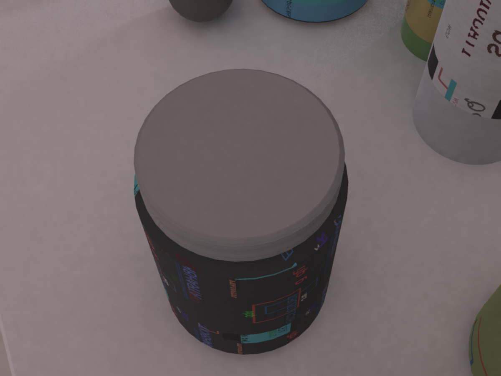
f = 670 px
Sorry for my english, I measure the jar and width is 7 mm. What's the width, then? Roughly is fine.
7 mm can't be right. It looks like about 7cm.

